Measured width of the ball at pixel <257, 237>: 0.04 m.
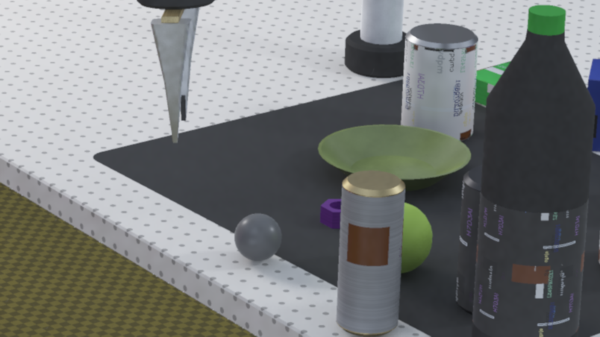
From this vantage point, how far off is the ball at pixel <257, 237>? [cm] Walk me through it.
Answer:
Actual size = 4.0 cm (your figure)
Endpoints: (234, 237), (280, 237)
Size in the image = 280 - 234 = 46 px
Focal length ≈ 2610 px
Depth = focal length * actual size / size in the image = 2610 * 4.0 / 46 = 227.0 cm
